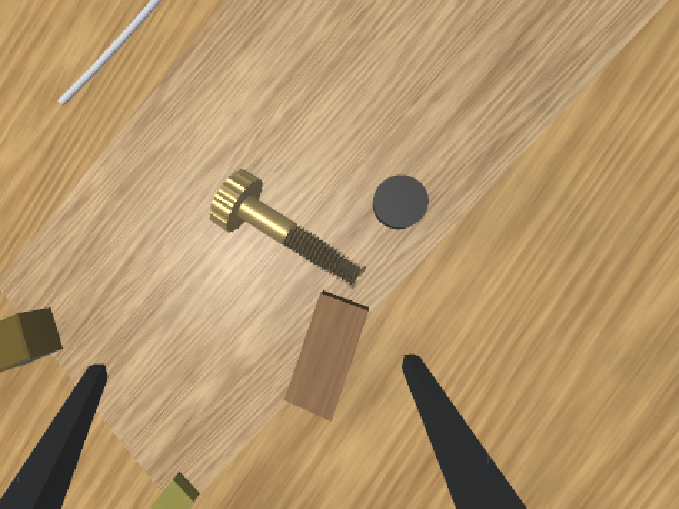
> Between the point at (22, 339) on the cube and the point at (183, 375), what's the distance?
About 0.109m.
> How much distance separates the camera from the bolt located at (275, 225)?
0.226m from the camera.
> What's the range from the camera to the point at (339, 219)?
Estimated at 0.251m.
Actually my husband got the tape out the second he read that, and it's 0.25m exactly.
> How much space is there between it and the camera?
Depth: 0.25m.
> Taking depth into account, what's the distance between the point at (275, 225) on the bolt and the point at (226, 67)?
Straight line: 0.122m.
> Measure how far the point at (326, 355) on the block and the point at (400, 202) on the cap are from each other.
It comes to 0.097m.
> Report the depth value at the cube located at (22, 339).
The depth is 0.231m.
